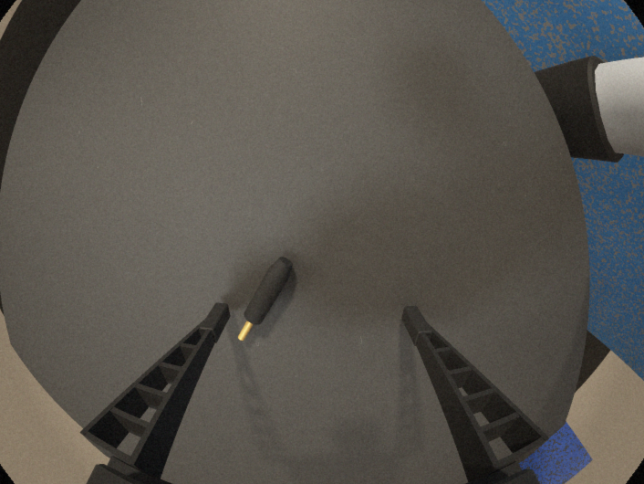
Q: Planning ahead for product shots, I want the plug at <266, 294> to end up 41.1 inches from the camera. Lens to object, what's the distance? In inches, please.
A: 4.3
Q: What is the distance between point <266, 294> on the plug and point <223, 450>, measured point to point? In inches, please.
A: 9.2
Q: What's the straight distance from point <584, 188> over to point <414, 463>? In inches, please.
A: 23.6
